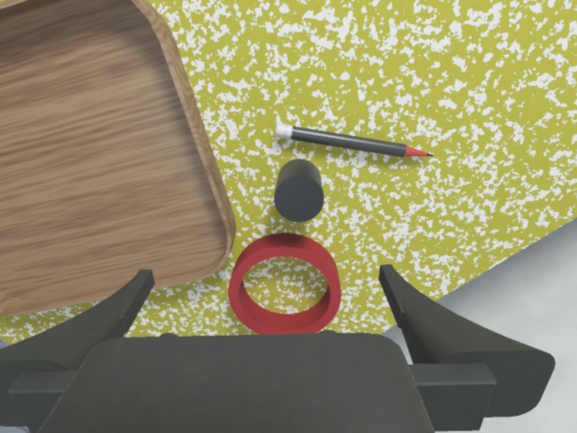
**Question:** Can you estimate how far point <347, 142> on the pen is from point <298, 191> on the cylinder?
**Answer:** They're about 5.4 centimetres apart.

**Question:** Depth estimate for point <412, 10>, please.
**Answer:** Close to 21.9 centimetres.

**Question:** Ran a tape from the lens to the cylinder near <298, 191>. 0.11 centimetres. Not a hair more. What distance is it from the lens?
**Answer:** 0.11 centimetres can't be right. It looks like about 22.7 centimetres.

